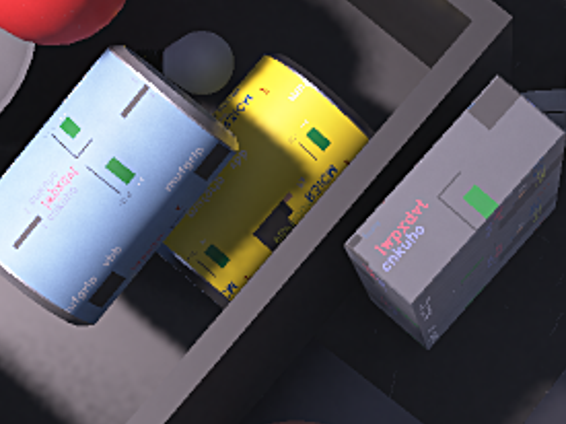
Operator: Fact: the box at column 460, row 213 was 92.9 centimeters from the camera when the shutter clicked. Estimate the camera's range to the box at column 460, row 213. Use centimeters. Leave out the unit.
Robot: 92.9
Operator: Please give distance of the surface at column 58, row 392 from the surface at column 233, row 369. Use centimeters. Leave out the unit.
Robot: 17.7
